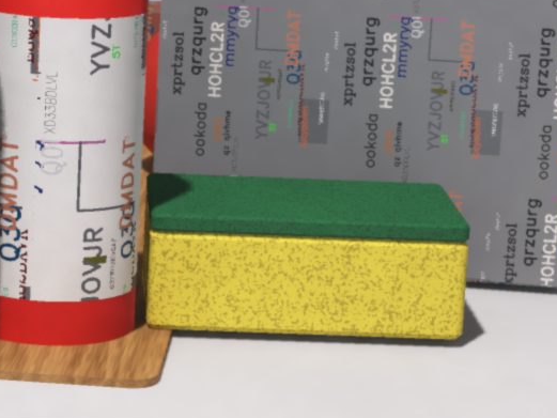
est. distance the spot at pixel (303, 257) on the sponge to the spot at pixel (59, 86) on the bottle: 11 cm
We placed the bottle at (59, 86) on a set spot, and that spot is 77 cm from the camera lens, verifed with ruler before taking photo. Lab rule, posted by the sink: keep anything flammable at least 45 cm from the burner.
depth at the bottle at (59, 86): 77 cm
